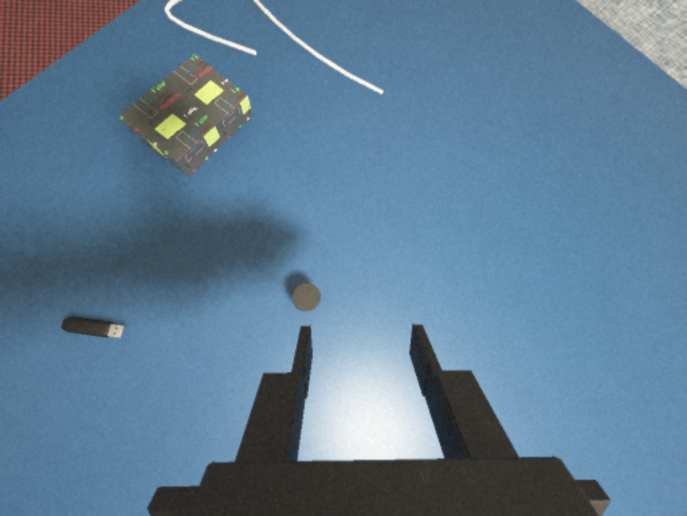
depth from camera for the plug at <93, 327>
The z-distance from the camera to the plug at <93, 327> is 28.1 centimeters.
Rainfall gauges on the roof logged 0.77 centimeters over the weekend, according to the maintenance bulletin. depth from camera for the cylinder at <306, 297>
The distance between the lens and the cylinder at <306, 297> is 30.1 centimeters.
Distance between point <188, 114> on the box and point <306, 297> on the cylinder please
Measured in 3D, the distance from point <188, 114> on the box to point <306, 297> on the cylinder is 23.8 centimeters.
